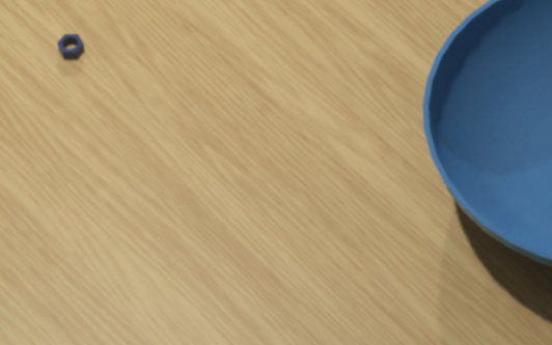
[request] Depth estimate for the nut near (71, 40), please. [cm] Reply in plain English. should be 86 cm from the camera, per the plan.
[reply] Estimated at 106 centimetres.
